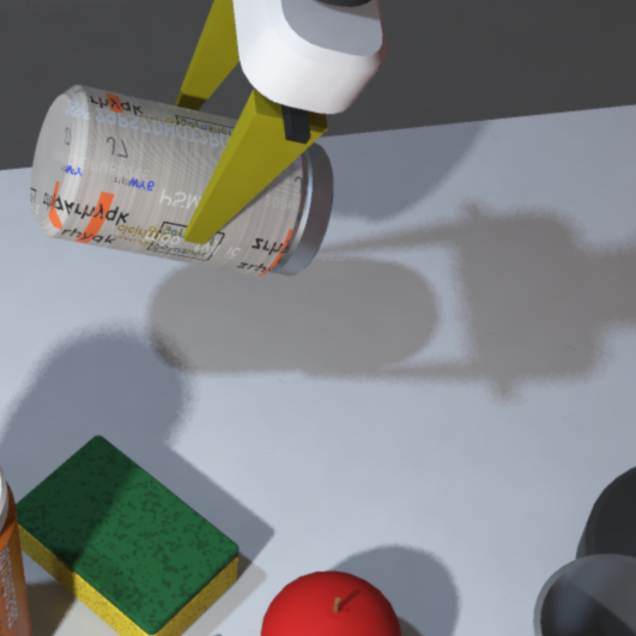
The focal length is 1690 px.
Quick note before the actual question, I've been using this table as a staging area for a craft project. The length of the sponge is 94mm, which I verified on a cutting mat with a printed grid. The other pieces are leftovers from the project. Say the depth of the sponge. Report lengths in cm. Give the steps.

True size = 9.4 cm (given)
Opposite edges: (48, 477), (203, 611)
Apparent size = √((203 − 48)² + (611 − 477)²) = 205 px
Distance = focal length × true size / apparent size = 1690 × 9.4 / 205 = 77.5 cm
